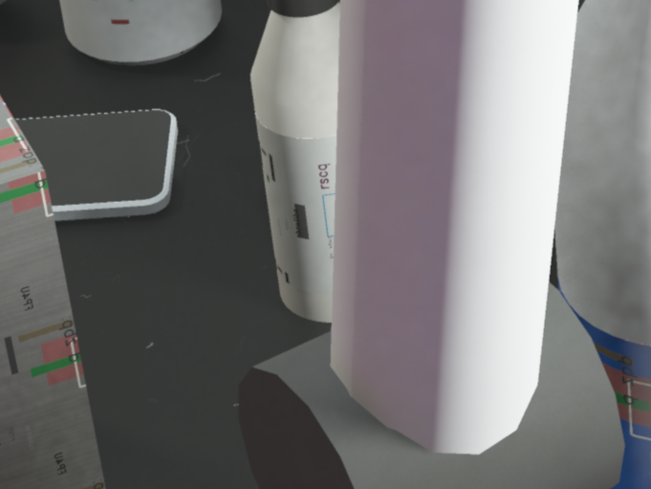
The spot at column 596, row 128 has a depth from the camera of 0.923 meters.
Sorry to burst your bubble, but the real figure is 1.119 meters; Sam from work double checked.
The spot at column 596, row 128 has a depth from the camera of 1.119 meters.
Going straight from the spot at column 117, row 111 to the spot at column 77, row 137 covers 0.043 meters.
